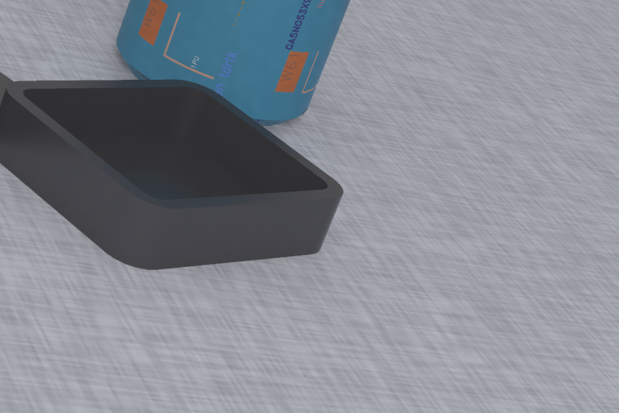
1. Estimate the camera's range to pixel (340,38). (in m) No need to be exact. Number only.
0.98
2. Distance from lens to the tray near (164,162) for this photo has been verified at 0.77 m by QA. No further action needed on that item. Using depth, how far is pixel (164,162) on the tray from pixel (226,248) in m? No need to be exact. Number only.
0.07
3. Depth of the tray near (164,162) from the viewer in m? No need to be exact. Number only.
0.77
